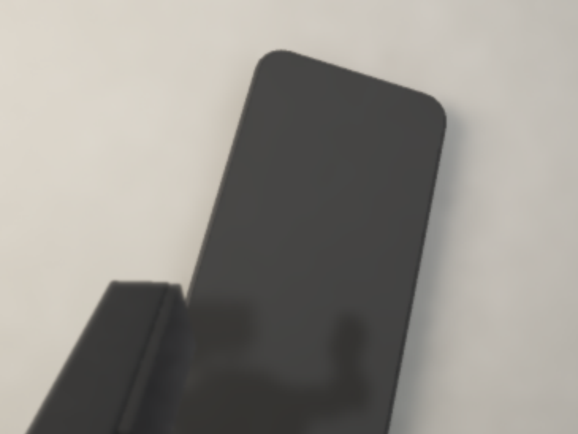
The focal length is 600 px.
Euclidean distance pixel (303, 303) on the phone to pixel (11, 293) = 91 millimeters
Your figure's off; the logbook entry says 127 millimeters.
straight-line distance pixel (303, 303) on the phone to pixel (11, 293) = 127 millimeters
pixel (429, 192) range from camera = 300 millimeters
